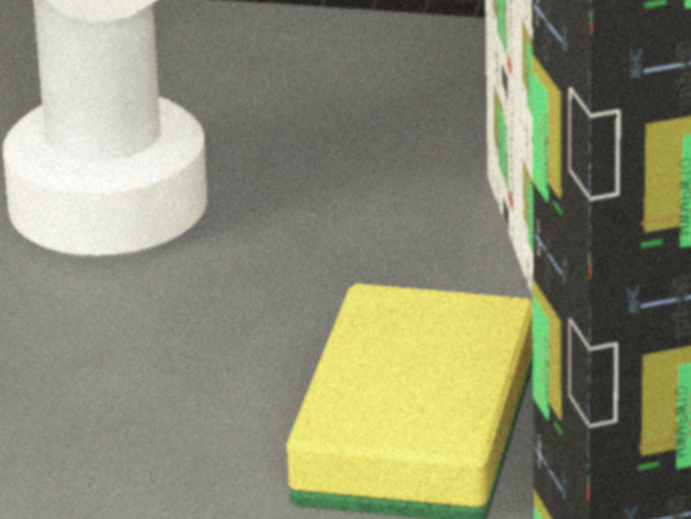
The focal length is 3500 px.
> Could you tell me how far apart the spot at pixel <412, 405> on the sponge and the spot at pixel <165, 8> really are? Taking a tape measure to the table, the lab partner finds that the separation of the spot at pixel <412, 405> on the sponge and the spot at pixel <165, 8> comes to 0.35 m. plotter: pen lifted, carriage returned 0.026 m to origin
0.35 m
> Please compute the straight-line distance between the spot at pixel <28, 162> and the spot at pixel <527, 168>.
0.184 m
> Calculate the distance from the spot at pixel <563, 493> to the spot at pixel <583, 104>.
0.146 m
